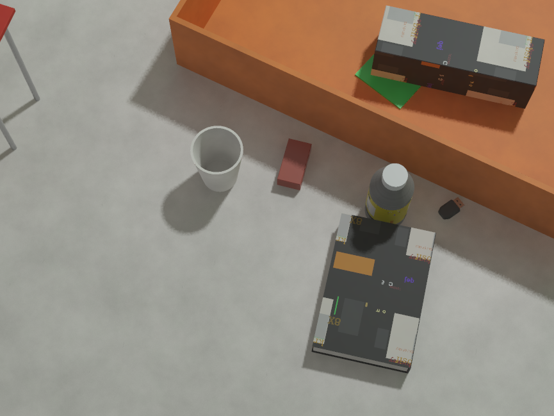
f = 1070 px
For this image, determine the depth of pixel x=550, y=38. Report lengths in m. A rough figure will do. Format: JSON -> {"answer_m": 1.5}
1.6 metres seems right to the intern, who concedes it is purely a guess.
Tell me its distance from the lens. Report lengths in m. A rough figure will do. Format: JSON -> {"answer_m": 1.5}
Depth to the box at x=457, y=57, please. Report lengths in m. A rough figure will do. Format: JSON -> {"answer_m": 1.4}
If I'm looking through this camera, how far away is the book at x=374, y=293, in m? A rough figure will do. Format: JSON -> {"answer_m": 1.3}
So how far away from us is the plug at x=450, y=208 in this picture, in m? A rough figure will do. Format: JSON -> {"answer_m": 1.4}
